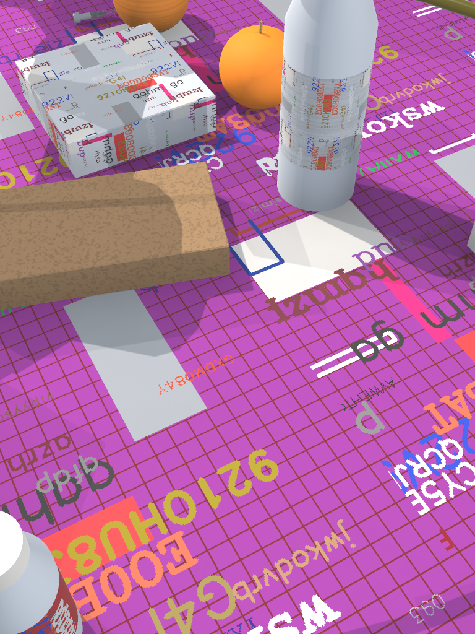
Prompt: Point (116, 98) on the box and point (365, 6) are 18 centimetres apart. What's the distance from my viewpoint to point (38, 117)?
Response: The distance between the lens and point (38, 117) is 52.1 centimetres.

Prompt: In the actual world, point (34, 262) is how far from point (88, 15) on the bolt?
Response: A string stretched from point (88, 15) on the bolt to point (34, 262) would measure 27.6 centimetres.

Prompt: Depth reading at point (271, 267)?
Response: Point (271, 267) is at a depth of 43.9 centimetres.

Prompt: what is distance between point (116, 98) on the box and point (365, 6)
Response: The Euclidean distance from point (116, 98) on the box to point (365, 6) measures 18 centimetres.

